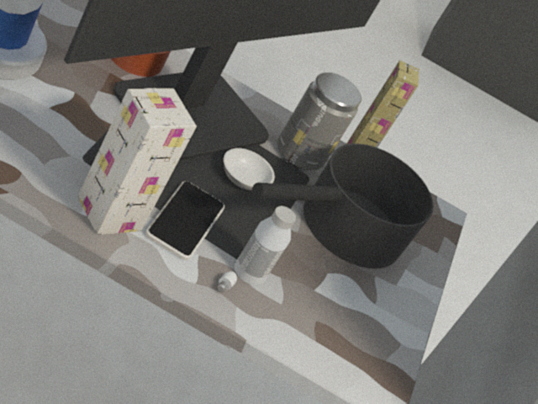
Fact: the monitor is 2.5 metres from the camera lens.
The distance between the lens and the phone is 2.35 metres.
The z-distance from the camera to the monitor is 2.5 metres.
